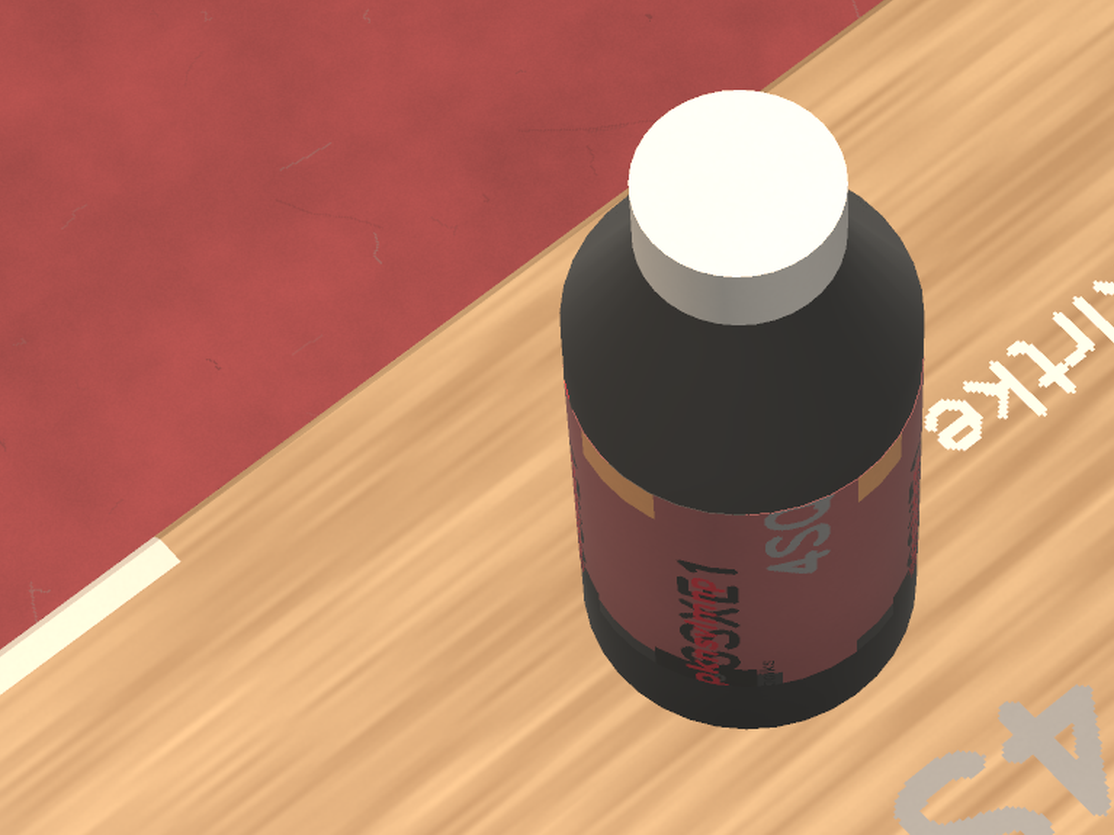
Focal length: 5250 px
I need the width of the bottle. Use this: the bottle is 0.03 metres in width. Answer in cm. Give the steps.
True size = 3.0 cm (given)
So the width is 3.0 cm.
